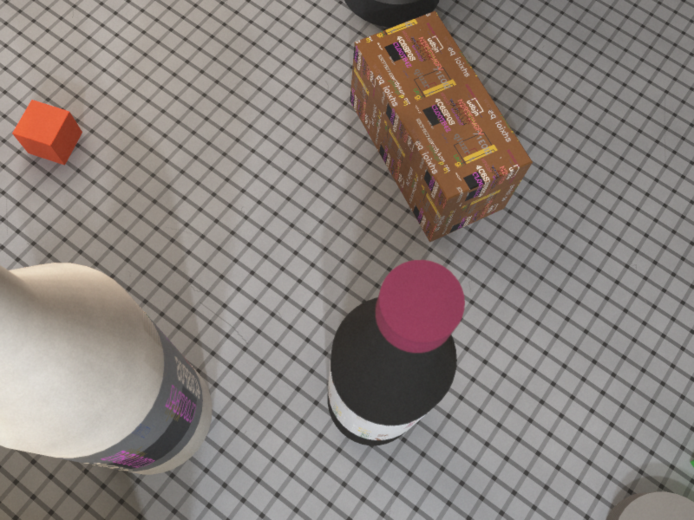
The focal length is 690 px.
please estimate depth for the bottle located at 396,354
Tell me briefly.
Estimated at 260 mm.

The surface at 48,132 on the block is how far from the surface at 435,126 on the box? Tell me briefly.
270 mm

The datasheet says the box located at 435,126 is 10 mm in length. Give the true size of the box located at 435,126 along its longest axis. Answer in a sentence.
About 148 mm, going by the photo. Is 10 mm a typo?

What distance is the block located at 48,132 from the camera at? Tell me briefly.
Close to 481 mm.

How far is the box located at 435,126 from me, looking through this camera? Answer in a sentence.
It's 444 mm away.

